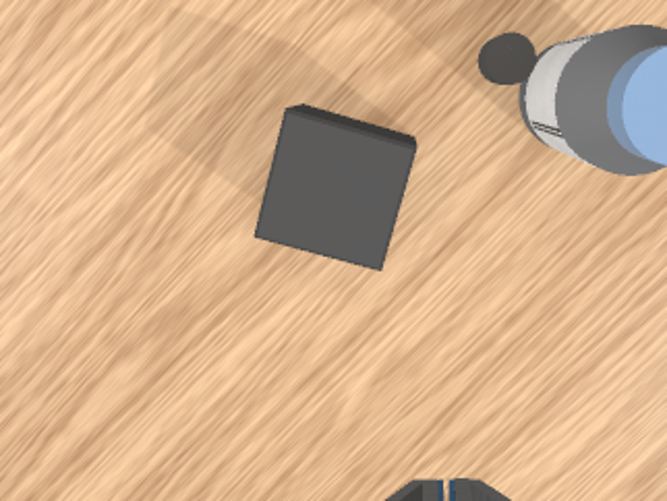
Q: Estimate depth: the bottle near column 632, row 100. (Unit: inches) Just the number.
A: 6.1
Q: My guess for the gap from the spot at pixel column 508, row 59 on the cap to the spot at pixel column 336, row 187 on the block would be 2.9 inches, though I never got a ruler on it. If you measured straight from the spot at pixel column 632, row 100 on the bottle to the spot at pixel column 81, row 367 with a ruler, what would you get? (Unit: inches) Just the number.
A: 9.8
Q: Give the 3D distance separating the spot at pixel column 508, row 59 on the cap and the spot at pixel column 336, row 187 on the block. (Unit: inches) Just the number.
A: 3.1
